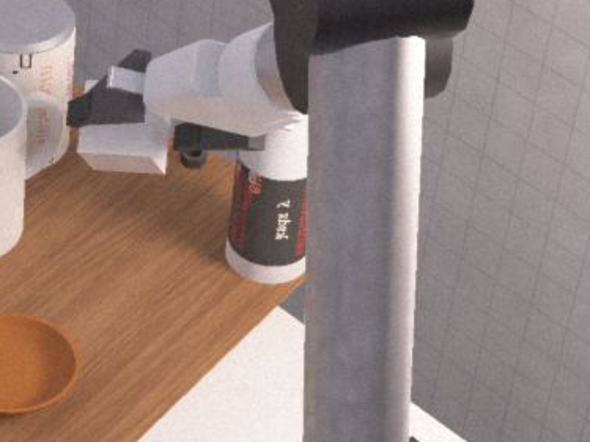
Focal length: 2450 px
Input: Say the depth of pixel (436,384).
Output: 208.3 cm
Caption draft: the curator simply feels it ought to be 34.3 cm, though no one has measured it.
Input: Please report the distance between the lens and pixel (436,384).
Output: 208.3 cm
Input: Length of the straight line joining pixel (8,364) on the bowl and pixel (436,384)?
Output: 64.7 cm
